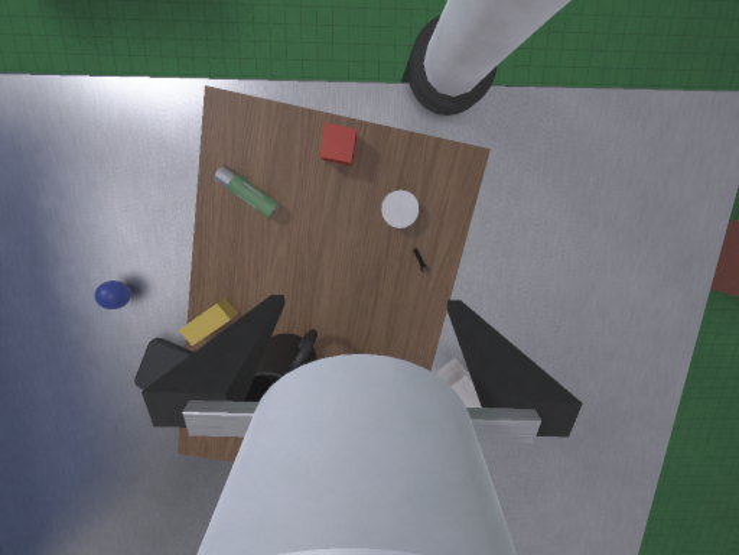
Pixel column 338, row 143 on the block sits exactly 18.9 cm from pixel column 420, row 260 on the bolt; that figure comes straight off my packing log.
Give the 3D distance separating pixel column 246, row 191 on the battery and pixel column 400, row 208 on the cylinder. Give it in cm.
20 cm
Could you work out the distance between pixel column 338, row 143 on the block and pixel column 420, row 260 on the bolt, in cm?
18.9 cm
